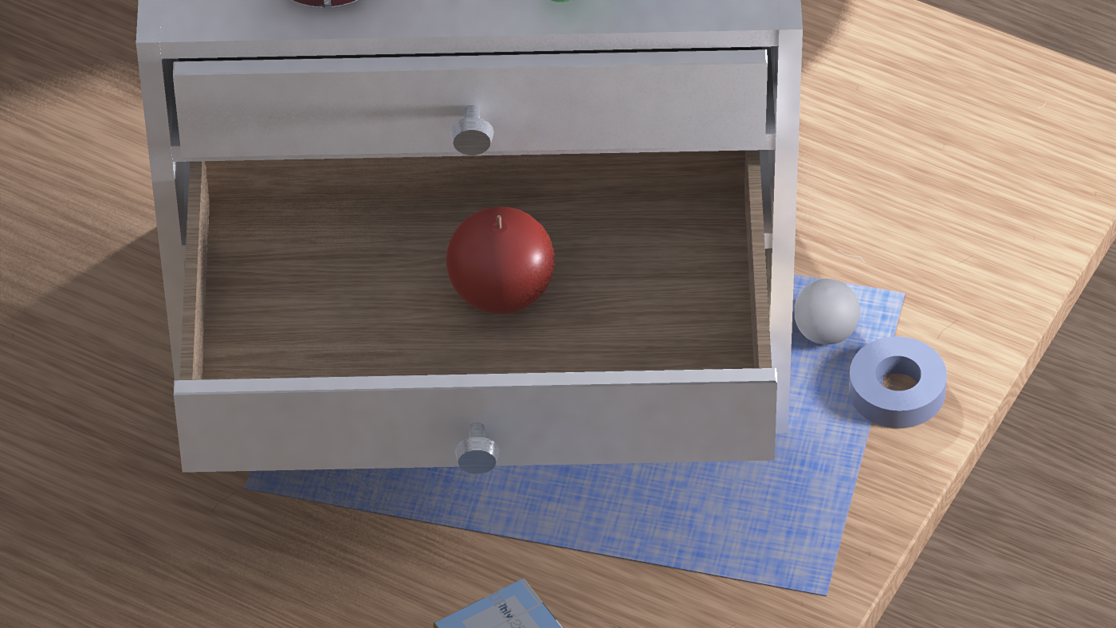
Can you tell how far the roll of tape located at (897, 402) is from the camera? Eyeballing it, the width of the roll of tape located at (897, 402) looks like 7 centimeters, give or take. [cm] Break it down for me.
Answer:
True size ≈ 6.7 cm
Edges: (849, 382), (945, 382)
Size in the image = 945 - 849 = 96 px
Focal length ≈ 4820 px
Distance = focal length × true size / size in the image = 4820 × 6.7 / 96 = 336.4 cm
